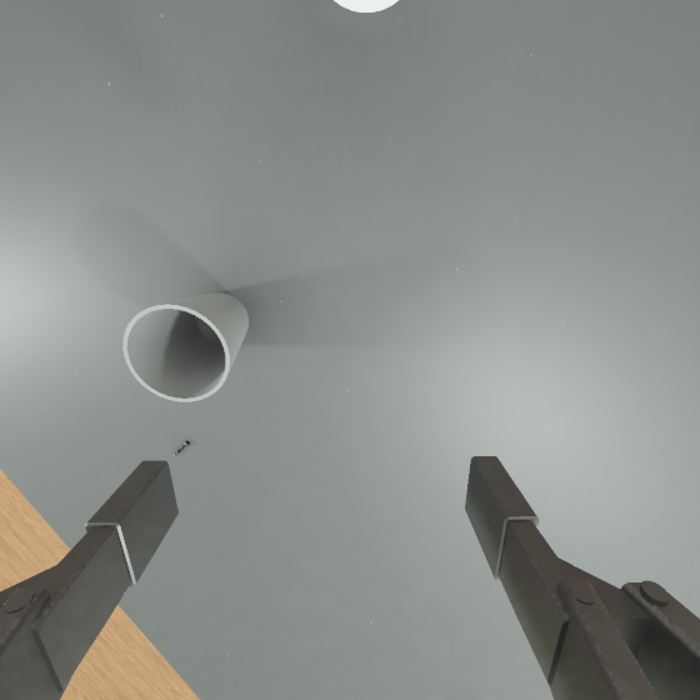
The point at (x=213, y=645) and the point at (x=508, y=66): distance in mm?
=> Around 798 millimetres.
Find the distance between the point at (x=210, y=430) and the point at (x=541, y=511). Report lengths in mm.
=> Around 422 millimetres.
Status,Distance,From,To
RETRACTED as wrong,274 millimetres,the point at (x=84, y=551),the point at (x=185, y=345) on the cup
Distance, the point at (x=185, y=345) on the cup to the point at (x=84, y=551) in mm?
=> Around 255 millimetres.
